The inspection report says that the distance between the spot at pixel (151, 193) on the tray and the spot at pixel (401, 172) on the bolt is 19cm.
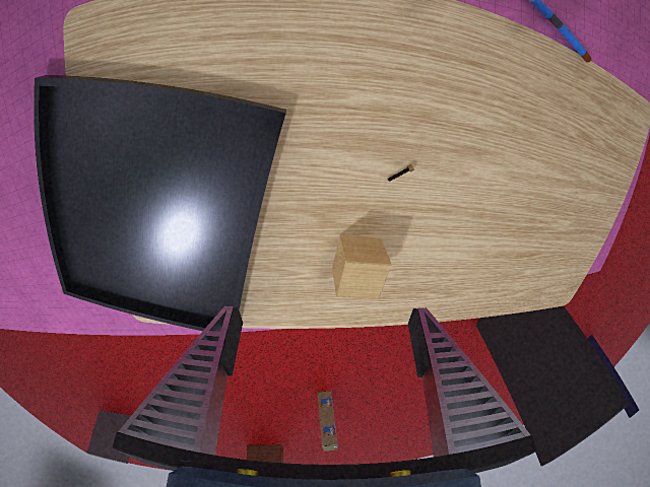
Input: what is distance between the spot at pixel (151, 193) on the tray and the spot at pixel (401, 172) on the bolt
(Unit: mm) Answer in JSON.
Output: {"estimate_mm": 190}
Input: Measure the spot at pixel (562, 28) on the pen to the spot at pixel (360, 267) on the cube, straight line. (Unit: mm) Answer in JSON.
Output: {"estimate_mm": 257}
